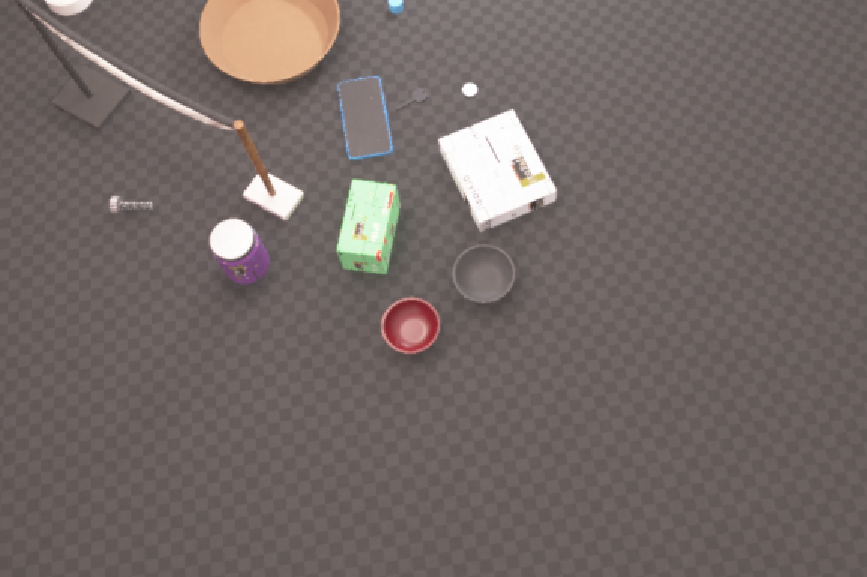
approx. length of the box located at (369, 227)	14 cm
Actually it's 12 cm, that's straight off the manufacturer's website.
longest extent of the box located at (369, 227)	12 cm
